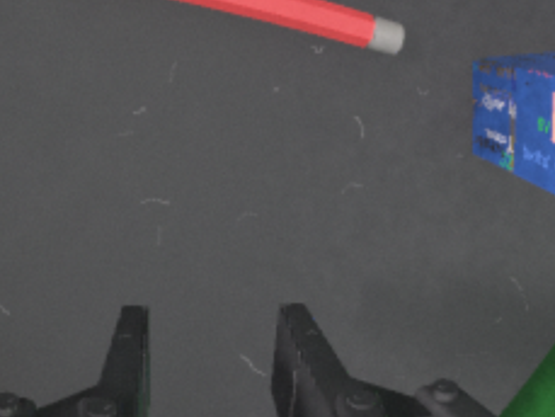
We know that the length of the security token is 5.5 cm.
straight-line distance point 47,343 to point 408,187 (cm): 13.9
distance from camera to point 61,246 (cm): 16.9
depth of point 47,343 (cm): 18
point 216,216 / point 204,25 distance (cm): 6.1
